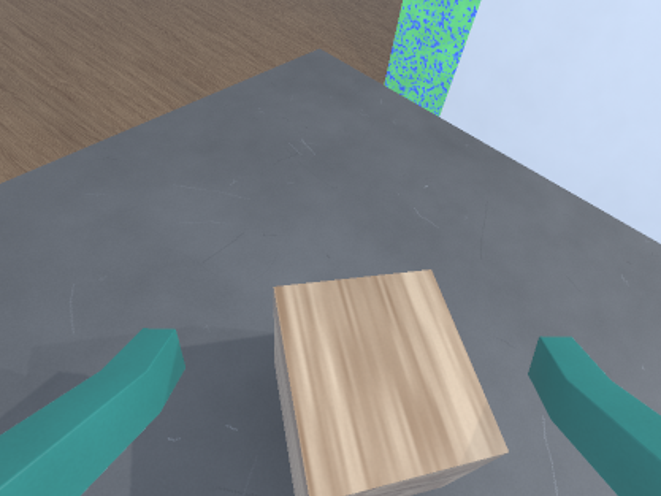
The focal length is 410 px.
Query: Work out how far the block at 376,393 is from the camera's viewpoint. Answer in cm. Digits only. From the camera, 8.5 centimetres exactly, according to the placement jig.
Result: 8.5
